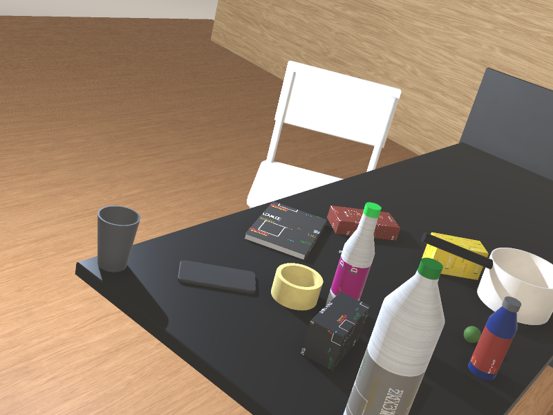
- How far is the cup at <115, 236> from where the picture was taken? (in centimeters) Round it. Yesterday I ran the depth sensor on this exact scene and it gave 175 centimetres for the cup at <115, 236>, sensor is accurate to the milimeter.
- 175 centimetres
